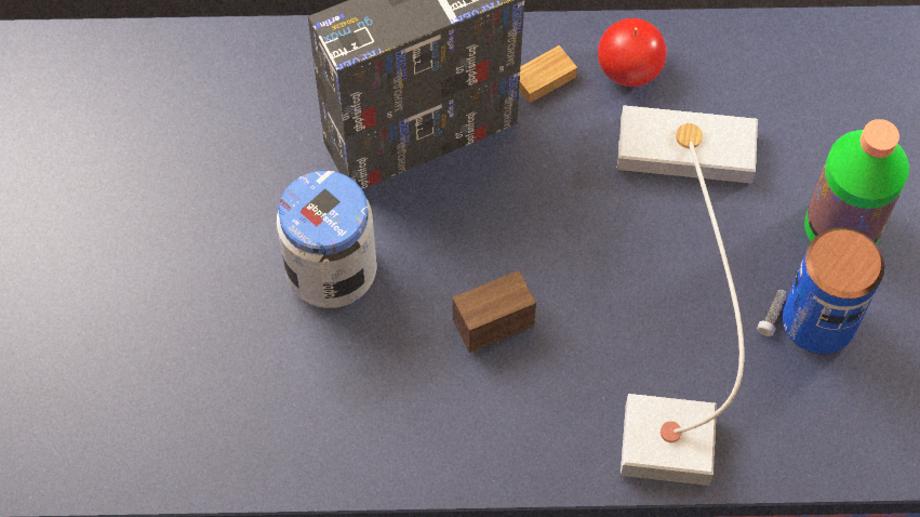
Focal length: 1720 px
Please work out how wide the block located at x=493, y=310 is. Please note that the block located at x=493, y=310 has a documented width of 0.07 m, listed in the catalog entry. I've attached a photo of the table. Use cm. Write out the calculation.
Actual size = 7.0 cm, as given
So the width is 7.0 cm.
